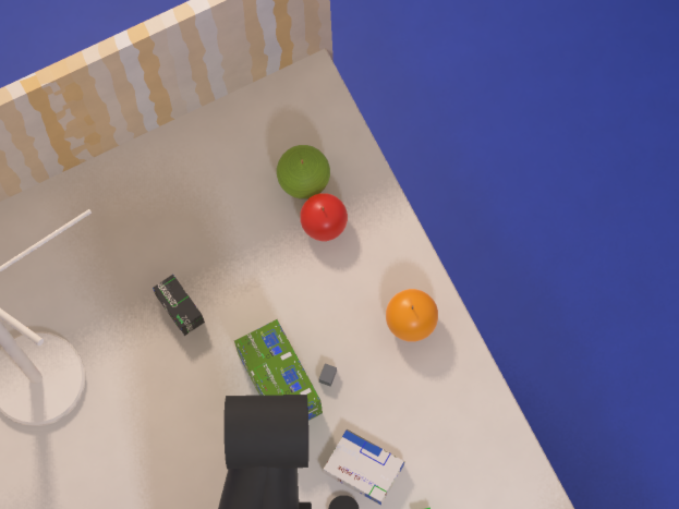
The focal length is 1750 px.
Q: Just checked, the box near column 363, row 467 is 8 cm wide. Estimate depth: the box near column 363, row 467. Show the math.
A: True span ≈ 8.0 cm (given)
Endpoints: (352, 487), (375, 446)
Span in pixels = √((375 - 352)² + (487 - 446)²) = 47 px
Depth = focal length × true span / span in pixels = 1750 × 8.0 / 47 = 297.9 cm
